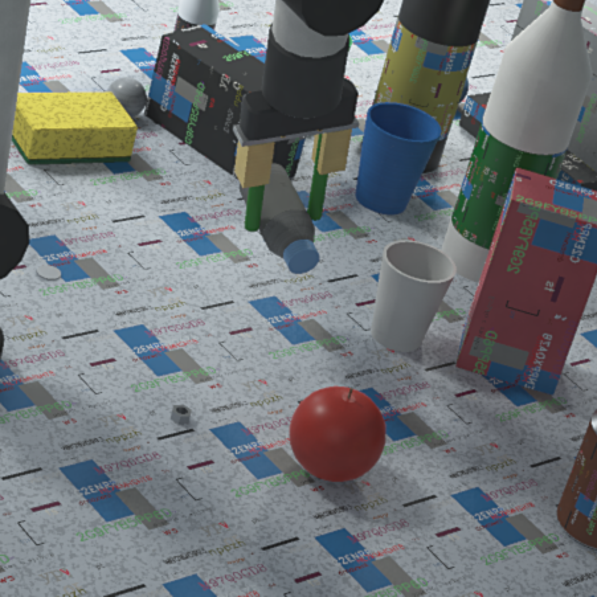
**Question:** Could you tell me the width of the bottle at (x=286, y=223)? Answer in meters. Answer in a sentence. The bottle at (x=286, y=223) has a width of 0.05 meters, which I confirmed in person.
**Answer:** The span of the bottle at (x=286, y=223) from edge to edge is 0.05 meters.

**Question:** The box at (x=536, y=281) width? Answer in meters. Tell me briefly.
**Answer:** The true width of the box at (x=536, y=281) is 0.11 meters.

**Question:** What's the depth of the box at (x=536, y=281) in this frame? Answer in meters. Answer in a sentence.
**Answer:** In camera coordinates, the box at (x=536, y=281) has a depth of 2.35 meters.

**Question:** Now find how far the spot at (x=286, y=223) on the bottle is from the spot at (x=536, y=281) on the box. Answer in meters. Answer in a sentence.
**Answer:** The direct distance between the spot at (x=536, y=281) on the box and the spot at (x=286, y=223) on the bottle works out to 0.27 meters.

